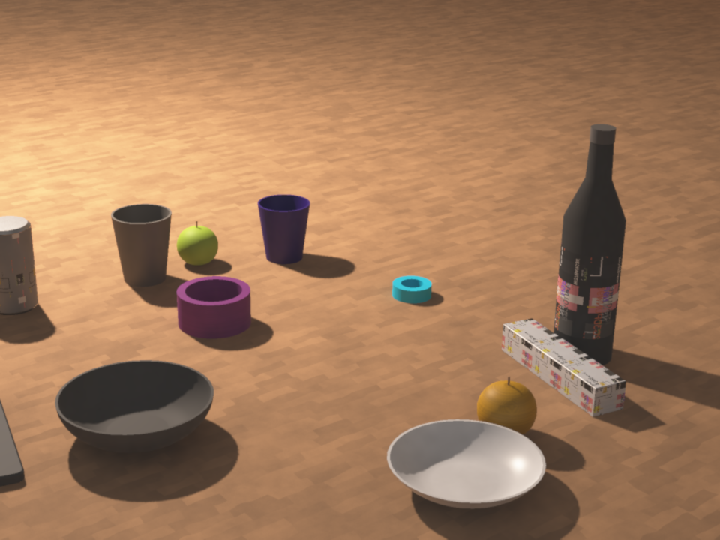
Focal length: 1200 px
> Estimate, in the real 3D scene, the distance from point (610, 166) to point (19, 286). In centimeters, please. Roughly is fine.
79
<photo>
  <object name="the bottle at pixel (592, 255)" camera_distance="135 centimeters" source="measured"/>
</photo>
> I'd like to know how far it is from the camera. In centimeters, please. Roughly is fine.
135
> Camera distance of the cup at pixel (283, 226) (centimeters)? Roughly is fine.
165
